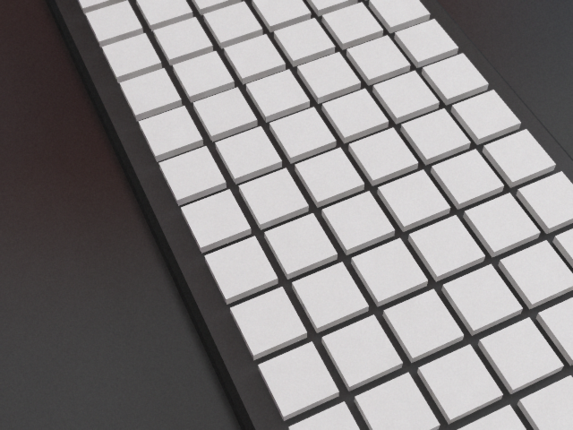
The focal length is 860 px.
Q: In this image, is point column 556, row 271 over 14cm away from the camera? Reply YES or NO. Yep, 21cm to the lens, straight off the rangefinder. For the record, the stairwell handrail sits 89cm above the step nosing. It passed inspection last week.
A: YES
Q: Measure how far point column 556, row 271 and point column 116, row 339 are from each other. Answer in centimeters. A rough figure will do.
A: 11cm
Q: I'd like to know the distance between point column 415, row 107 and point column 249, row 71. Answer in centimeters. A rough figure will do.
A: 5cm
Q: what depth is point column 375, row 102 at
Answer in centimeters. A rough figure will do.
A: 25cm
